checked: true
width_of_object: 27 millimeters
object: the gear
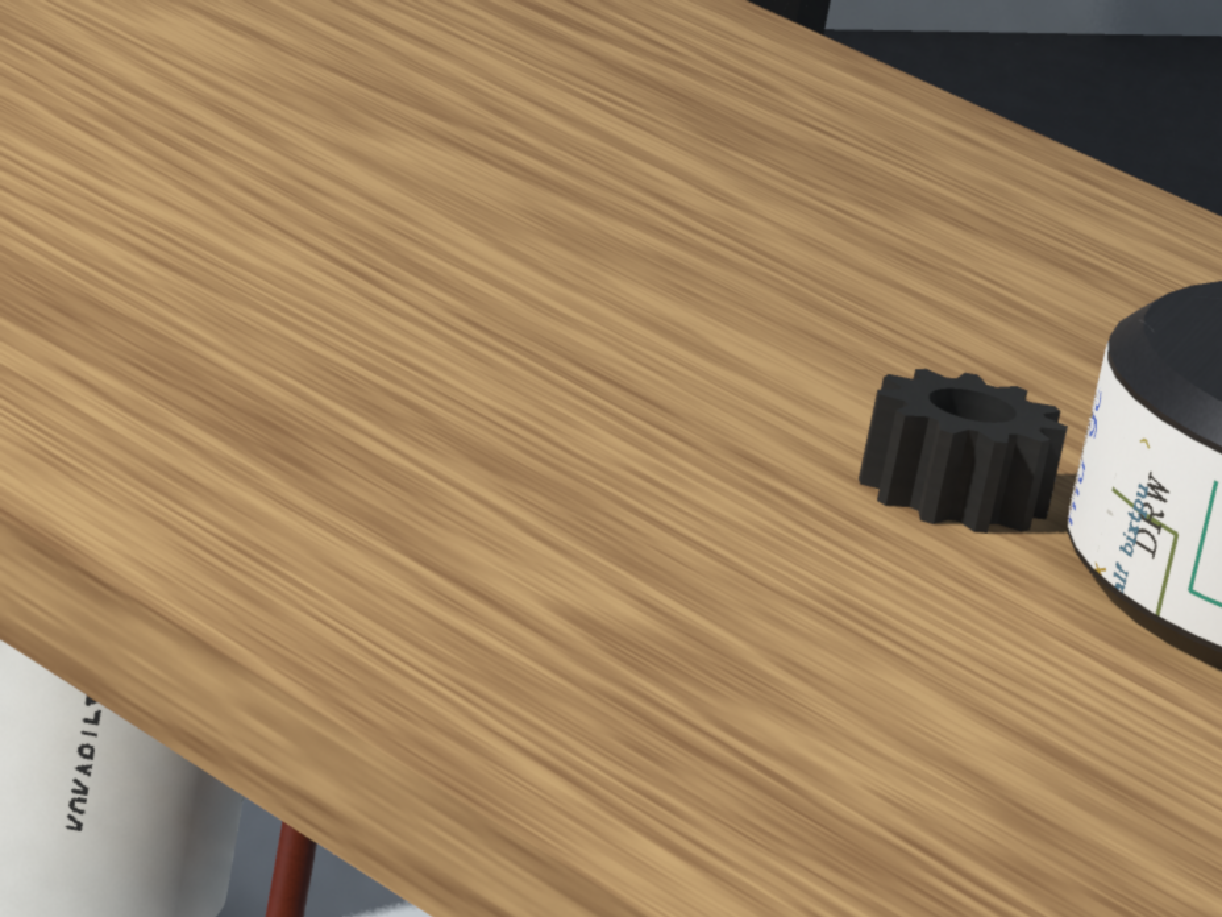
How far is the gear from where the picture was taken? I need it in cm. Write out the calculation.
True size ≈ 2.7 cm (as stated)
Edge pixels: (869, 431), (1056, 471)
Apparent size = sqrt((1056 - 869)^2 + (471 - 431)^2) = 191 px
Focal length ≈ 5090 px
Depth = focal length * true size / apparent size = 5090 * 2.7 / 191 = 72.0 cm
